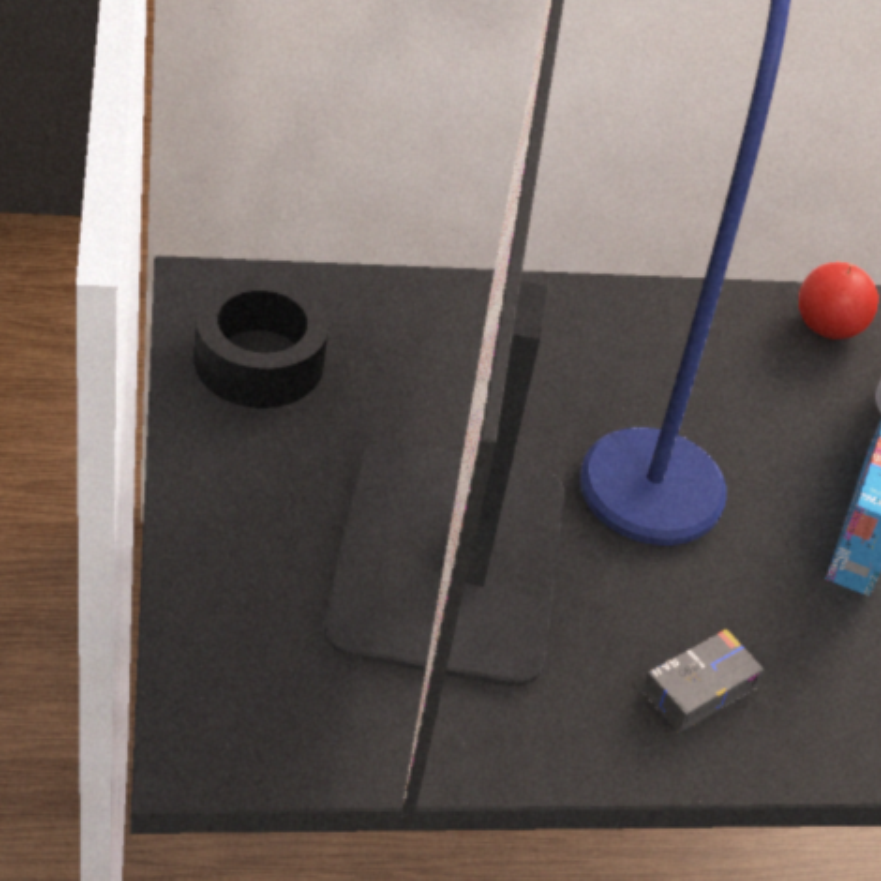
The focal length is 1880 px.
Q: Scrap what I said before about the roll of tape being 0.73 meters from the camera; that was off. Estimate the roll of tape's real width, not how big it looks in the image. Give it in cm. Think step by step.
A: Distance ≈ 156.4 cm
Edges: (194, 338), (325, 345)
Span in the image = √((325 - 194)² + (345 - 338)²) = 131 px
Actual span = distance × span in the image / focal length = 156.4 × 131 / 1880 = 10.9 cm
